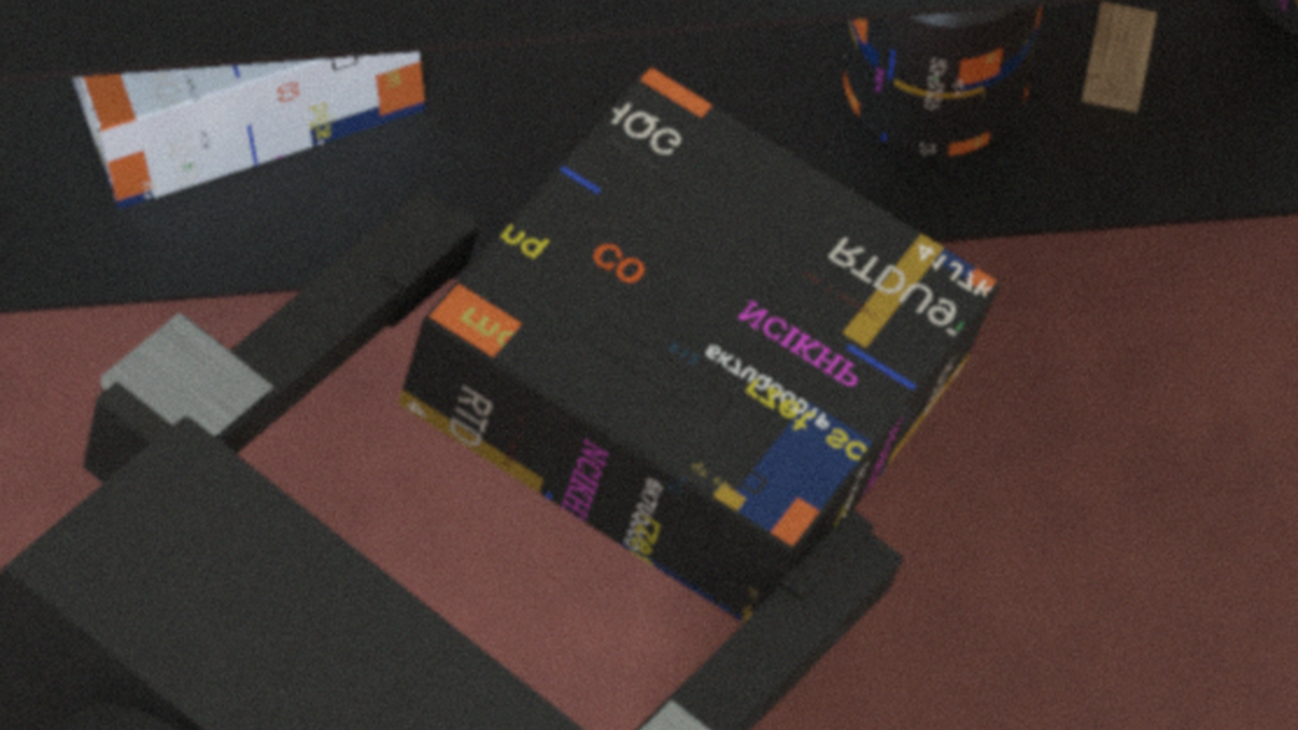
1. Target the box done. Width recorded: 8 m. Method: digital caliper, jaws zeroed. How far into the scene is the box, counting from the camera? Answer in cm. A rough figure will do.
The box sits about 82 cm away.
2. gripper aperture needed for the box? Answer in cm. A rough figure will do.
It looks closer to 8 cm, so I'd double-check that 8 m.
